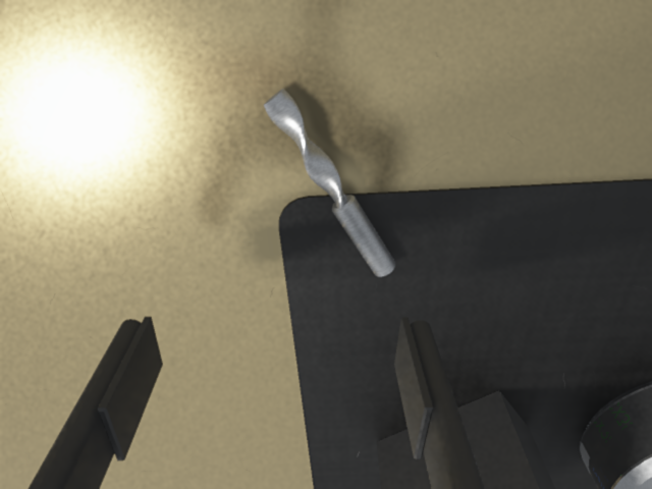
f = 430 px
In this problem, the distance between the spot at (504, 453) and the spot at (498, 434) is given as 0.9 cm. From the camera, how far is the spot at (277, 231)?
16.2 cm

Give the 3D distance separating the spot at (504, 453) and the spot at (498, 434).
0.9 cm

